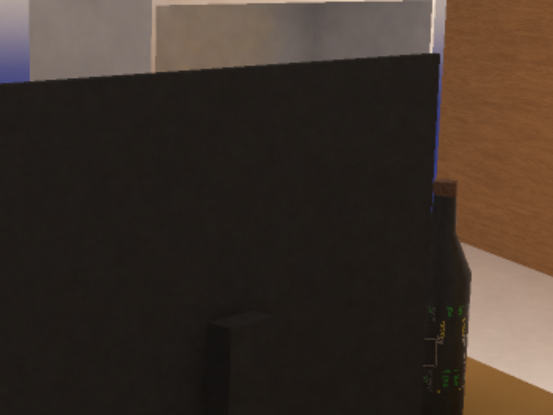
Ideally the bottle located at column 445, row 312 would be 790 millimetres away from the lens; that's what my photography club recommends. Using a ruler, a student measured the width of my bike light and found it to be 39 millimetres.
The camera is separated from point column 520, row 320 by 5513 millimetres.
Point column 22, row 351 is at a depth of 941 millimetres.
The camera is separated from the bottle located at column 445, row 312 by 1675 millimetres.
